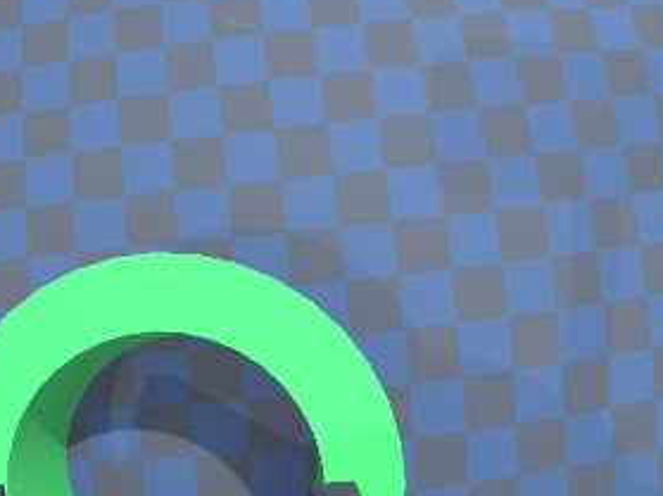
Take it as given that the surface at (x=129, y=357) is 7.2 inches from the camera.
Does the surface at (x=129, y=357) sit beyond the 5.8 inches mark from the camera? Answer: yes
